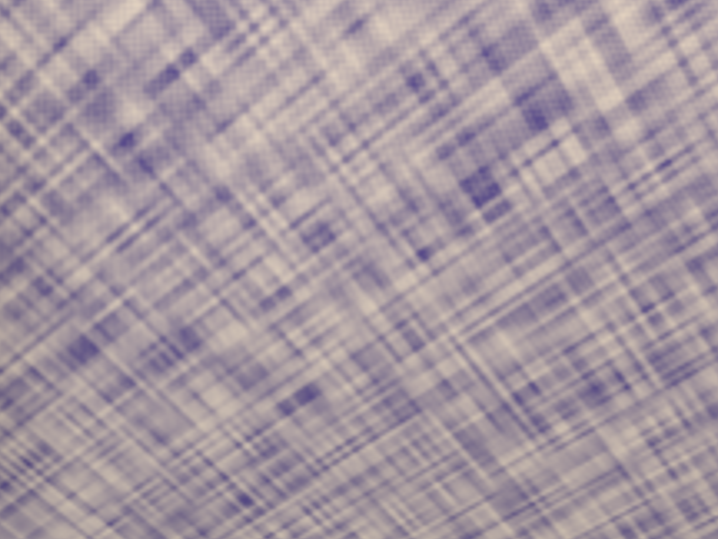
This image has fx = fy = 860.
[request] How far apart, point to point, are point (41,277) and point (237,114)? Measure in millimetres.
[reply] 63
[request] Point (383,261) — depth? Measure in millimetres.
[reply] 219
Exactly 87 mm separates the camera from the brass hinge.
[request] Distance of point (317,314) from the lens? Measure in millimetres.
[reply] 222
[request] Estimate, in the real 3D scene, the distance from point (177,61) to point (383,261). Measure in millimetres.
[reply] 69
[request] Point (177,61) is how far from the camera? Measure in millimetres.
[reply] 189
